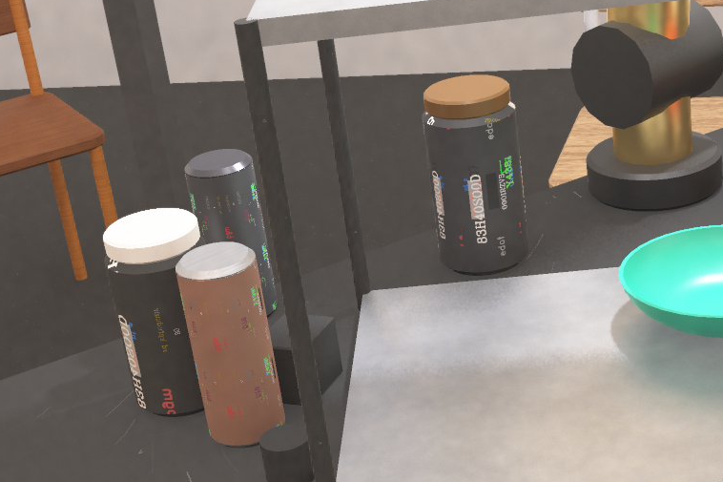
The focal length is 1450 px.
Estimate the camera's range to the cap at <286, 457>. 36.4 inches from the camera.
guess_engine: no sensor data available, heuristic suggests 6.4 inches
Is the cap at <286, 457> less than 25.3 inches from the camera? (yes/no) no
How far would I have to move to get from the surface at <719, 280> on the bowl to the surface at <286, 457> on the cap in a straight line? Straight line: 14.4 inches.
